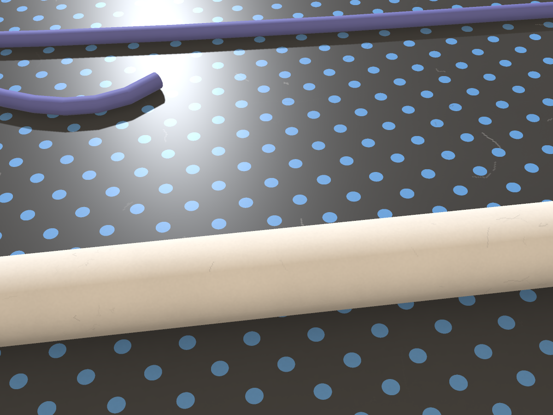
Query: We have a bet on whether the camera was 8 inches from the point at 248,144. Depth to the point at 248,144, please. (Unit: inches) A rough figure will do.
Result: Approximately 10 inches.
